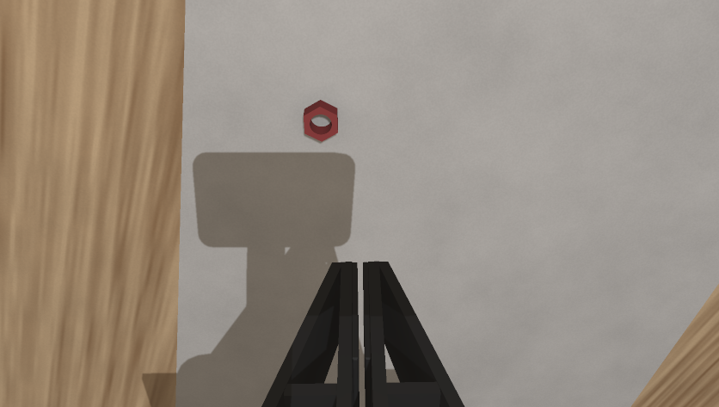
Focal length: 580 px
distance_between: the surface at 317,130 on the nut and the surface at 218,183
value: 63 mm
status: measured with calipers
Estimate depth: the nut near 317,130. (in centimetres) 28 cm
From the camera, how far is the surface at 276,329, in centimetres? 36.2 cm
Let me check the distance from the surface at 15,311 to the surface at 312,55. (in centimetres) 24.5 cm
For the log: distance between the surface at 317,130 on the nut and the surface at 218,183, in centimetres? 6.3 cm
